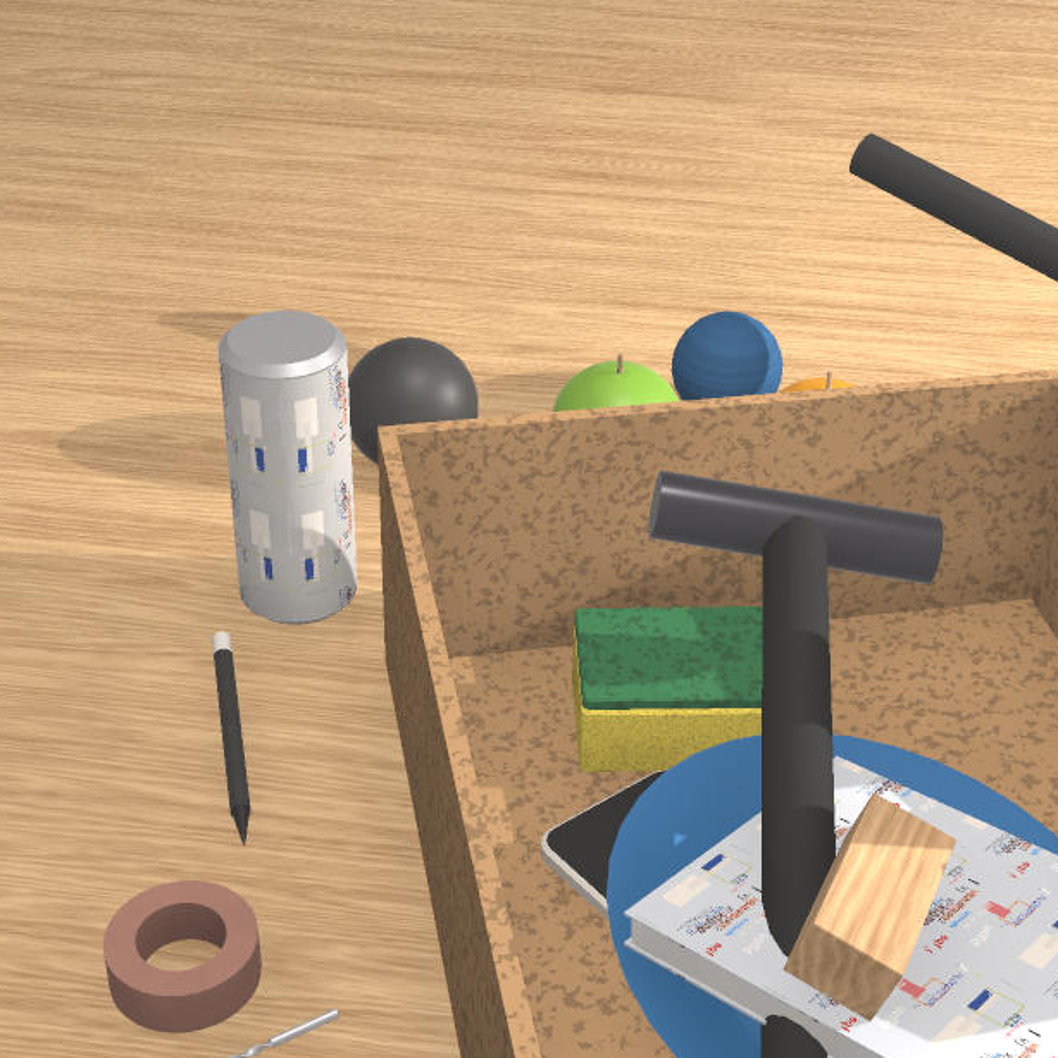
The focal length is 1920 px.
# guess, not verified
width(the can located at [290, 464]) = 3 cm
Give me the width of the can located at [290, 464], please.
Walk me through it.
Distance ~ 81.3 cm
Edges: (229, 469), (350, 464)
Size in pixels = sqrt((350 - 229)**2 + (469 - 464)**2) = 121 px
True size = distance * size in pixels / focal length = 81.3 * 121 / 1920 = 5.1 cm
